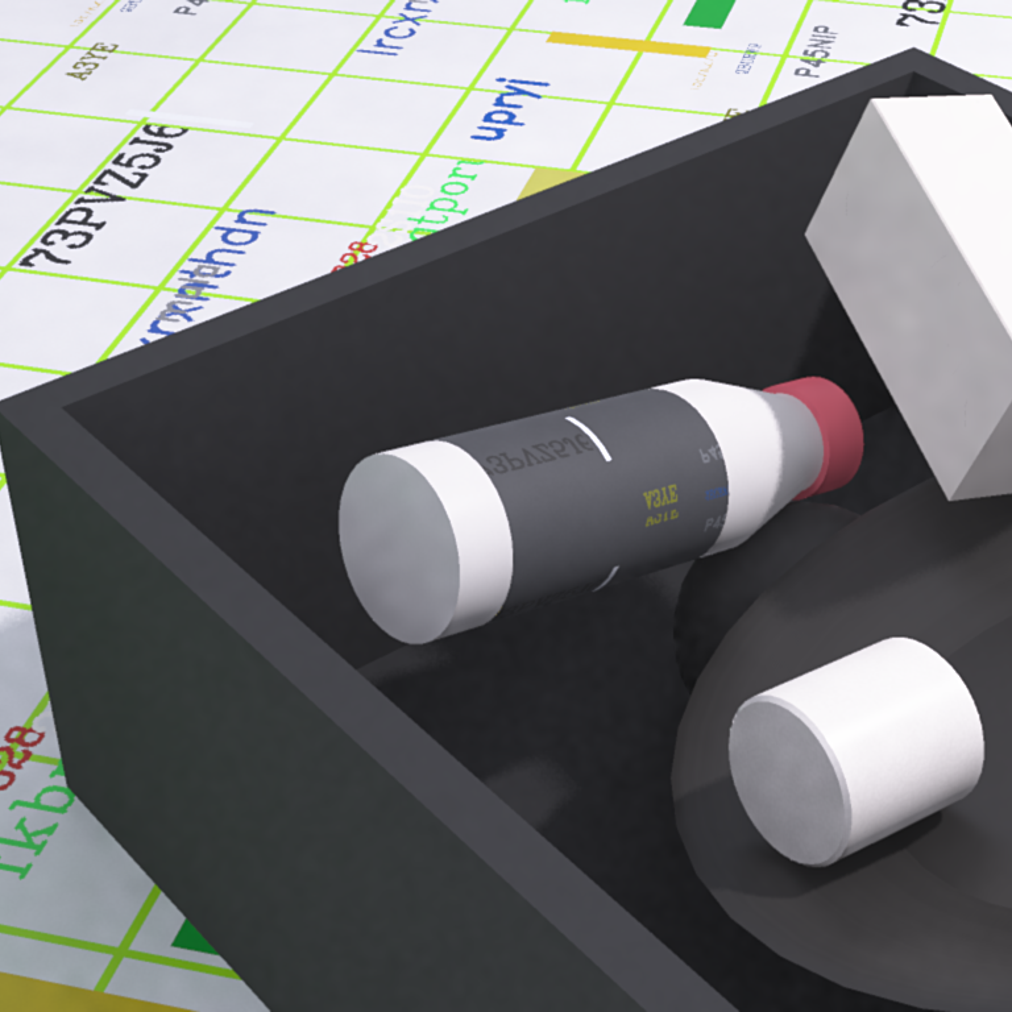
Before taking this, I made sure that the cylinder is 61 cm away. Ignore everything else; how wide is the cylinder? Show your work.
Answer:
Distance from the camera = 61.0 cm (your figure)
Edge pixels: (816, 669), (897, 831)
Apparent span = sqrt((897 - 816)^2 + (831 - 669)^2) = 181 px
Focal length ≈ 2330 px
Actual span = distance from the camera * apparent span / focal length = 61.0 * 181 / 2330 = 4.7 cm
